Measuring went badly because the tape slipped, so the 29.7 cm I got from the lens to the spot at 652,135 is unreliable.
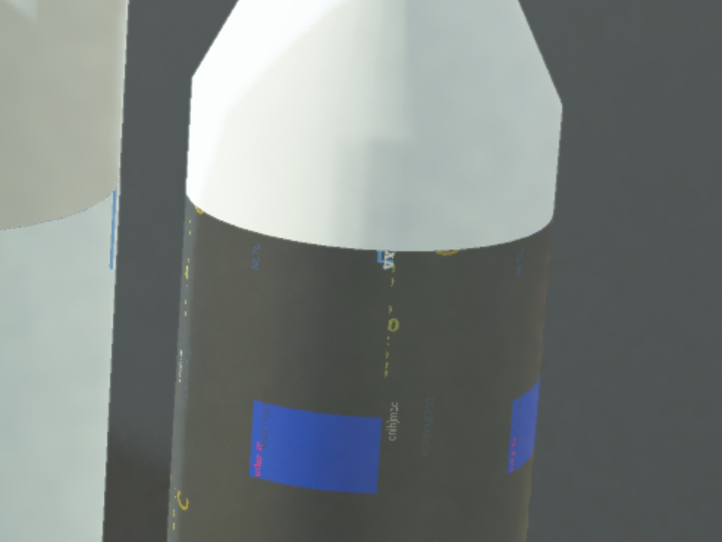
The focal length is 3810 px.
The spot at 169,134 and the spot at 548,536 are 16.9 cm apart.
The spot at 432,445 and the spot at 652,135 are 45.5 cm apart.
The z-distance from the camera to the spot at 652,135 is 111.4 cm.
